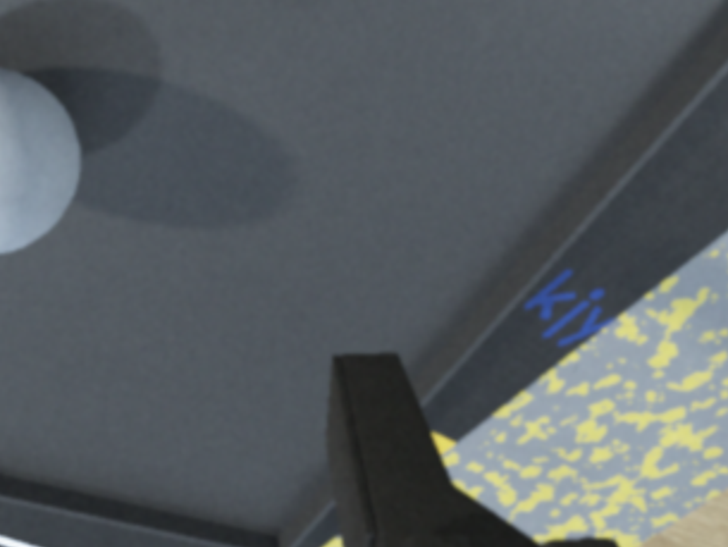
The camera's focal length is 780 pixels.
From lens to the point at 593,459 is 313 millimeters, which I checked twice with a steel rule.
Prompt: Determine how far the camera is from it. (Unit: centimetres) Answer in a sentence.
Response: Measured from the camera, the point at 593,459 is 31.3 cm away.

